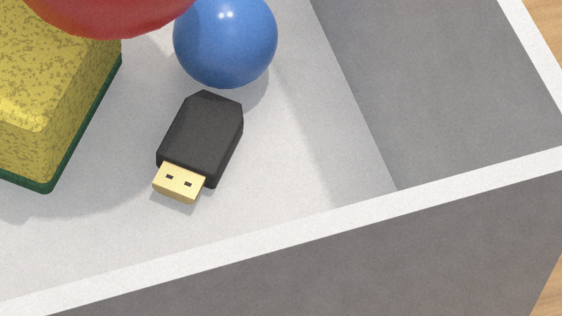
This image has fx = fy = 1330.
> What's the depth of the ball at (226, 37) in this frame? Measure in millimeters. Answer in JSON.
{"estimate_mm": 406}
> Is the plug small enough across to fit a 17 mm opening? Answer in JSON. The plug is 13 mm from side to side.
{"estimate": true}
